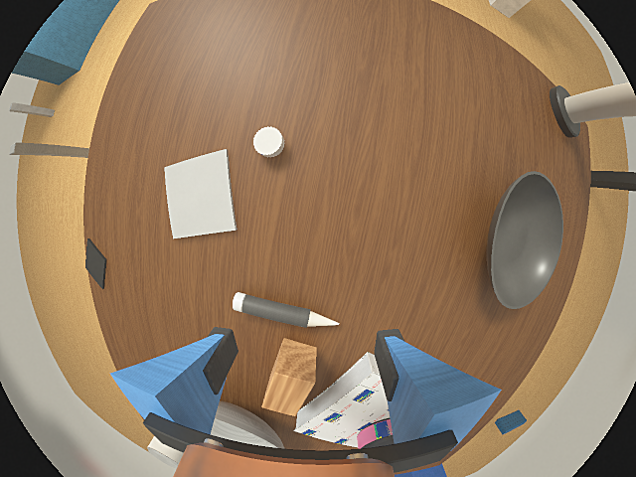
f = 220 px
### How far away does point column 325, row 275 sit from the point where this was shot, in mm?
200

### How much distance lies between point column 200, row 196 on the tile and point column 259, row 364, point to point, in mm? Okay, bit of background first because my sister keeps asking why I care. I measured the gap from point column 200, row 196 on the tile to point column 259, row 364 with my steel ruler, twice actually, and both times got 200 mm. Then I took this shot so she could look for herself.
200

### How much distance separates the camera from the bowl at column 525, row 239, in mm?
185

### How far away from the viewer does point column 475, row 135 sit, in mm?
170

